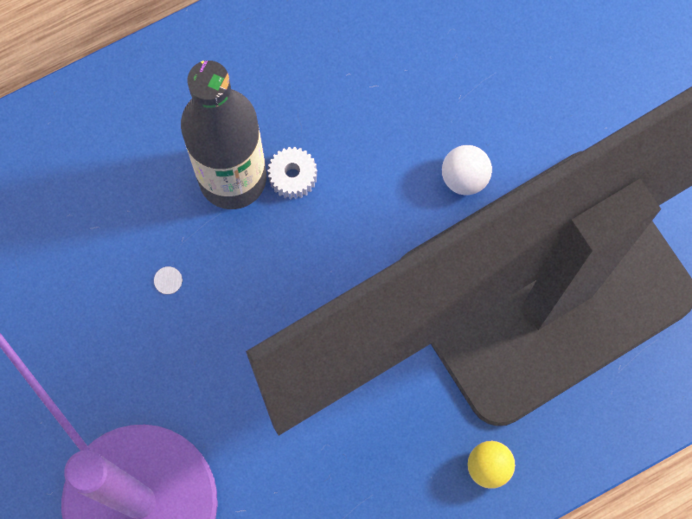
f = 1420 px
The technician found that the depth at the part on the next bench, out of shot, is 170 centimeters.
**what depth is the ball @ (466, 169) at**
120.2 centimeters.

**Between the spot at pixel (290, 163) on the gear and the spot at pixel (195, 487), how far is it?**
28.7 centimeters.

